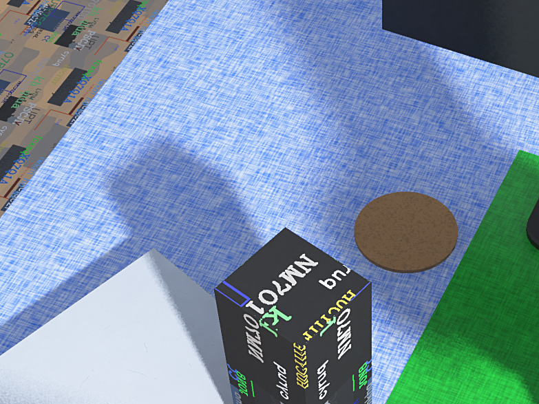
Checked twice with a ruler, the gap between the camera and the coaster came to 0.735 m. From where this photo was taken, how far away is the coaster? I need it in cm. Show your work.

Depth ~ 73.5 cm, as given
Answer: 73.5 cm
